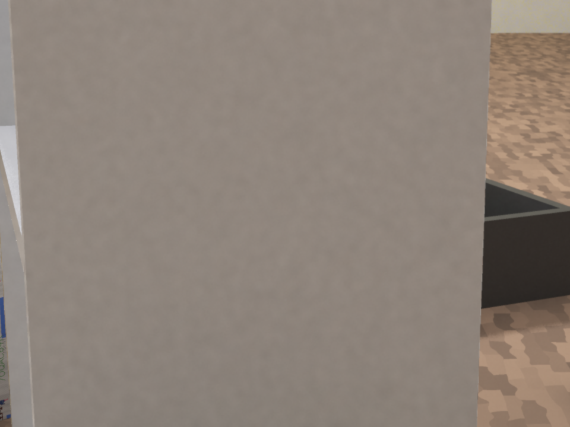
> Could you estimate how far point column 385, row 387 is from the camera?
0.474 meters
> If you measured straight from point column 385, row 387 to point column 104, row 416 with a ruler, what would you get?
0.109 meters
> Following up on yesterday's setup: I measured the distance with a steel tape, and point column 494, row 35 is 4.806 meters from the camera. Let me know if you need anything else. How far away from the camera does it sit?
4.806 meters
